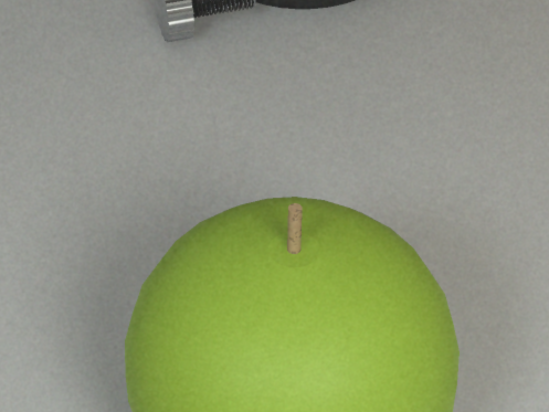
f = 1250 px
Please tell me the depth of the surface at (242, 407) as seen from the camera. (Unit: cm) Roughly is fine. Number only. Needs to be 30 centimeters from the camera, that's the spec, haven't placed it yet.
22
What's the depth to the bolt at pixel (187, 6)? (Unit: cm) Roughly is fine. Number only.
37
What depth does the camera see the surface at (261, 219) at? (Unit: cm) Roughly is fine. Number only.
24
